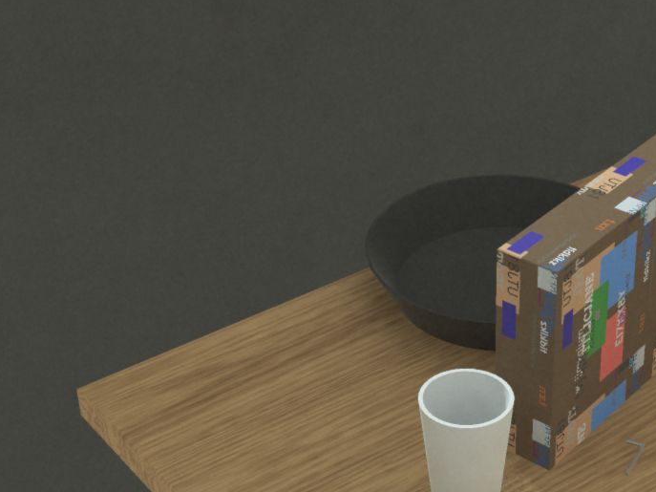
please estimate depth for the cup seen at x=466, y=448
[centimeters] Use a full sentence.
The camera depth at the cup seen at x=466, y=448 is 106.9 cm.
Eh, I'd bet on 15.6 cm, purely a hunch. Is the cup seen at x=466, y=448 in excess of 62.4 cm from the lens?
Yes.
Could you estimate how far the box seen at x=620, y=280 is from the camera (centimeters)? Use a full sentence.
The depth of the box seen at x=620, y=280 is 115.3 cm.
